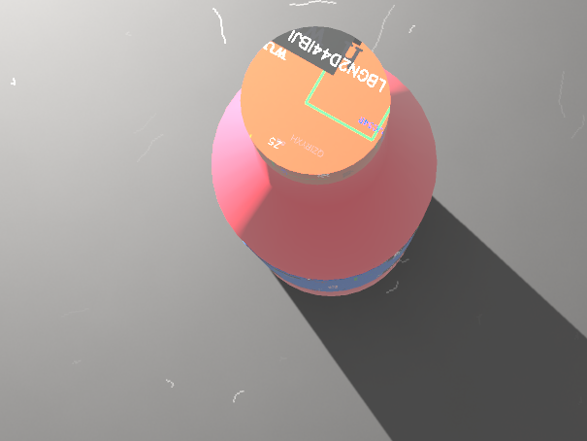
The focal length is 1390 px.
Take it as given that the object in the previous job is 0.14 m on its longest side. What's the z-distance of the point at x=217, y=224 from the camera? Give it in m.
about 0.509 m
